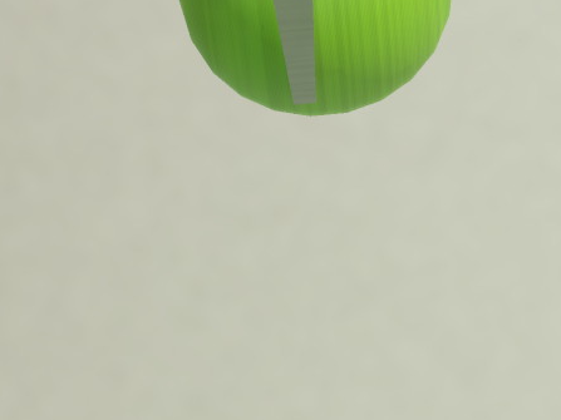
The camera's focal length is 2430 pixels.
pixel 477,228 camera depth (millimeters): 1470
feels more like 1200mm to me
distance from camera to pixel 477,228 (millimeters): 1470
